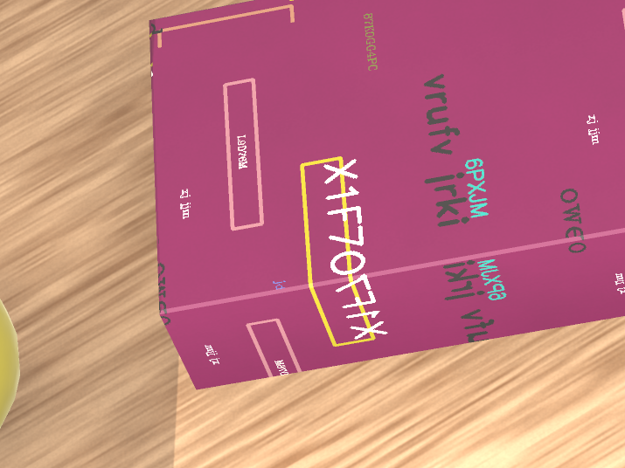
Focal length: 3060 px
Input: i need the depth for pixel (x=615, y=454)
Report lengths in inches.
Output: roughly 30.3 inches
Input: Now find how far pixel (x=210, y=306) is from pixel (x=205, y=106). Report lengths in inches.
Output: roughly 2.5 inches
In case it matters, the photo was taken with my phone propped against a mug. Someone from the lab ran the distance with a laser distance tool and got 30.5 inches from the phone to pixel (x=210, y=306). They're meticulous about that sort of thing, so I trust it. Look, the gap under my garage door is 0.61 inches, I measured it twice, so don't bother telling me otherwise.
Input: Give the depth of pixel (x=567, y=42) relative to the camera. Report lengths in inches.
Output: roughly 31.3 inches
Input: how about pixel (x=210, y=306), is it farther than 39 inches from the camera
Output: no
